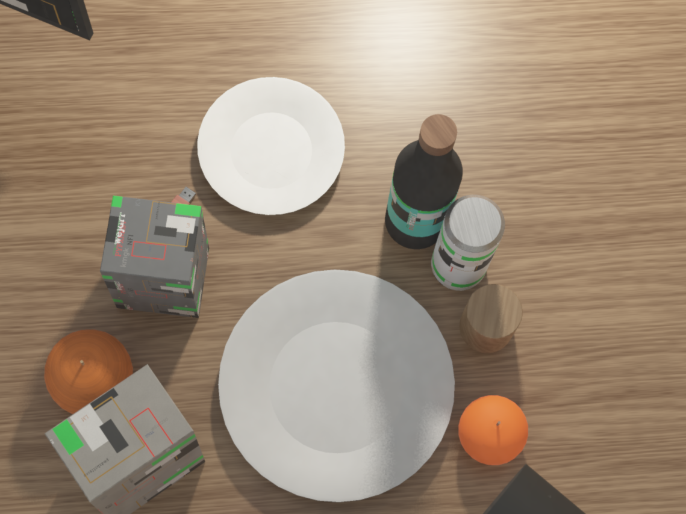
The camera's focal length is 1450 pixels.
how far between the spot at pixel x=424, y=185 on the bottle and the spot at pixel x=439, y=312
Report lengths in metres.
Approx. 0.177 meters.
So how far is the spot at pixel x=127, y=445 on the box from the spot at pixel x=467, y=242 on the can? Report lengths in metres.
Approx. 0.338 meters.
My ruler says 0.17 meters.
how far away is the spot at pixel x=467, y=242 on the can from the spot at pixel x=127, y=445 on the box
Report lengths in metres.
0.17 meters.
